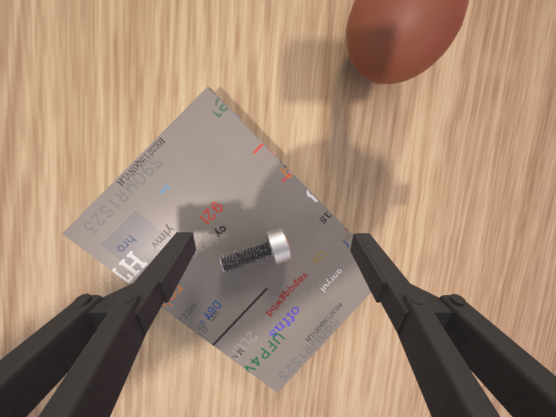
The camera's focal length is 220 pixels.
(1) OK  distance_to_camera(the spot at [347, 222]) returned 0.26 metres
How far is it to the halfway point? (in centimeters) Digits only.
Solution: 13
